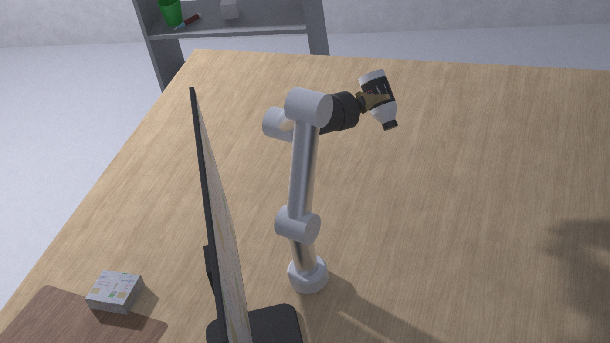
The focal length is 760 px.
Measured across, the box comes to 0.3 ft.
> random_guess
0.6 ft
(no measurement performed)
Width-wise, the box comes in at 0.3 ft.
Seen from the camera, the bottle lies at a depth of 4.9 ft.
